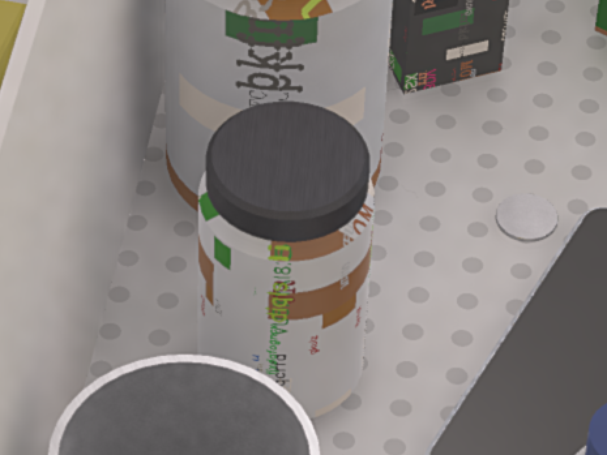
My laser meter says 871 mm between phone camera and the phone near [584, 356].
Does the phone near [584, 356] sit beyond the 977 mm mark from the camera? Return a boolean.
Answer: False
